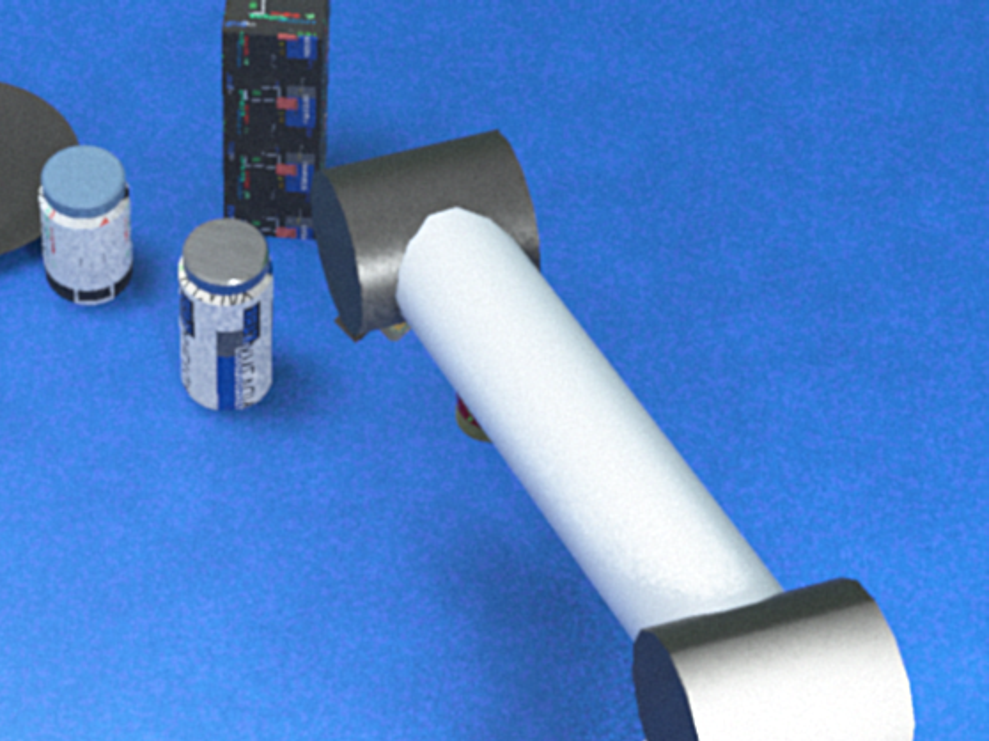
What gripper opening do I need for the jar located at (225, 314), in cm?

The jar located at (225, 314): about 6 cm.

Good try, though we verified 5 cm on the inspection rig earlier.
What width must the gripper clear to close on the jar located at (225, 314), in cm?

No need to estimate: it's 5 cm.

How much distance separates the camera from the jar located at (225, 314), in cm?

That's 185 cm.

